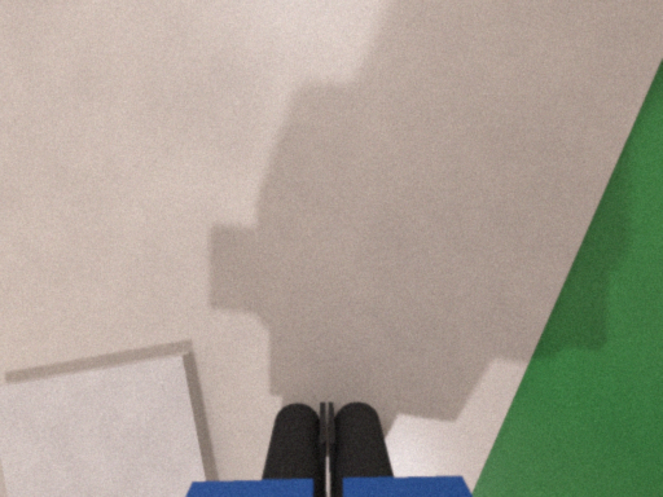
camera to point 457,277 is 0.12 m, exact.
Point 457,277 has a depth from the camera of 0.12 m.
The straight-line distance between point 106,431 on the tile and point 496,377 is 0.11 m.
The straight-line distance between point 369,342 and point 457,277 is 0.03 m.
